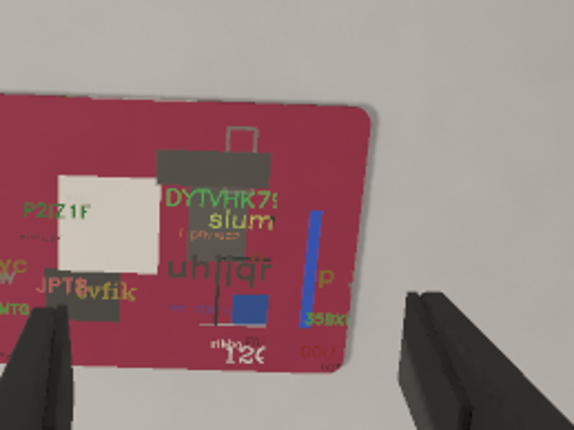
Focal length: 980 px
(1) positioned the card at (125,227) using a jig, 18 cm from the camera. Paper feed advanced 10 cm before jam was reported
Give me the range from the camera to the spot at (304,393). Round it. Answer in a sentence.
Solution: Along the camera's viewing axis, the spot at (304,393) is 20 cm out.
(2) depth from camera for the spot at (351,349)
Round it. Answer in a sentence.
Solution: The camera sees the spot at (351,349) at a depth of 20 cm.
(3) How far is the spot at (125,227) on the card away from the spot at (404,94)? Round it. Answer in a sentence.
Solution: The 3D distance between the spot at (125,227) on the card and the spot at (404,94) comes to 6 cm.
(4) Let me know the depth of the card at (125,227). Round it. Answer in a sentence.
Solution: The card at (125,227) is at a depth of 18 cm.
